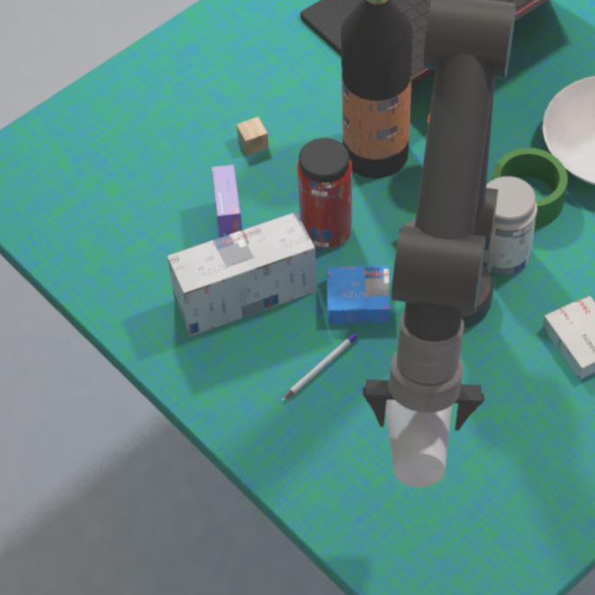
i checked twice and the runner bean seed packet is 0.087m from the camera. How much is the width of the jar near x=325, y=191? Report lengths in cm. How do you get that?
Depth: about 202.6 cm
Edges: (298, 193), (351, 192)
Size in pixels = sqrt((351 - 298)^2 + (193 - 192)^2) = 53 px
Focal length: about 1650 px
Real size = depth * size in pixels / focal length = 202.6 * 53 / 1650 = 6.5 cm
